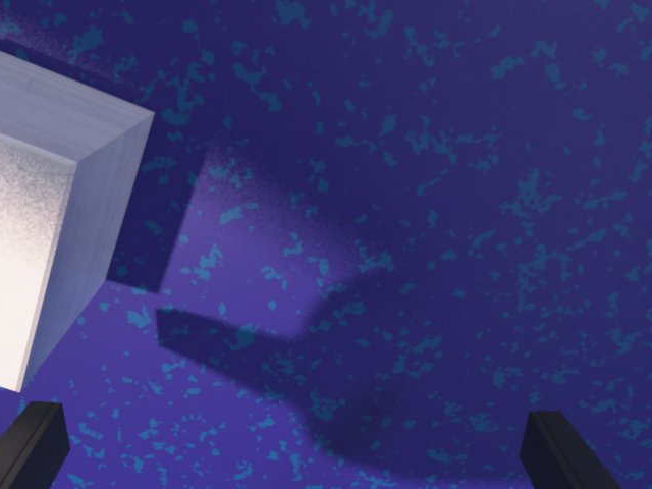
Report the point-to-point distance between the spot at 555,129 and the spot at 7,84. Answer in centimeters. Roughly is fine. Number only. 11
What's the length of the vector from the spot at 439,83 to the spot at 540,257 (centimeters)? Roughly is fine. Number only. 5
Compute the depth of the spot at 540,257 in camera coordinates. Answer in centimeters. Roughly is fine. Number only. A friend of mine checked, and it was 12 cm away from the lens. 12
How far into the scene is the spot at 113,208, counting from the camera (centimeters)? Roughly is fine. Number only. 10
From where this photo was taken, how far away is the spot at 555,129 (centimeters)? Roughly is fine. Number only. 11
